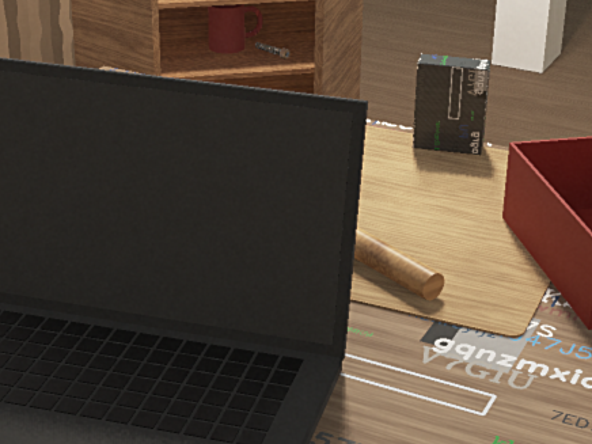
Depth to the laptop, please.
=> 986 millimeters
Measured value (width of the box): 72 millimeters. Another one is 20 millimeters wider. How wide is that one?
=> 92 millimeters
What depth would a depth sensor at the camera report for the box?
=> 1302 millimeters
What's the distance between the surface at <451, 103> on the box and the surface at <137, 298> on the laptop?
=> 453 millimeters
